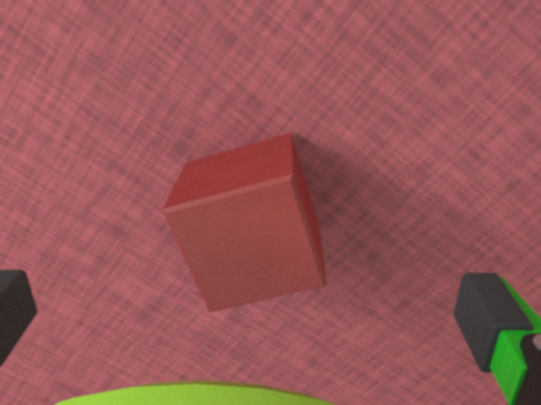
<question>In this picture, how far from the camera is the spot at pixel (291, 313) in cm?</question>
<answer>21.3 cm.</answer>
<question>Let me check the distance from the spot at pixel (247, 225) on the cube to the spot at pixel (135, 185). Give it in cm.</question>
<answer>6.4 cm.</answer>
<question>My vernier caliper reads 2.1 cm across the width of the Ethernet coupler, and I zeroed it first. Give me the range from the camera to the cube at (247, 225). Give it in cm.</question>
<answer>14.5 cm.</answer>
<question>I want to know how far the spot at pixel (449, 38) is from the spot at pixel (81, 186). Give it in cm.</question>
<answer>14.7 cm.</answer>
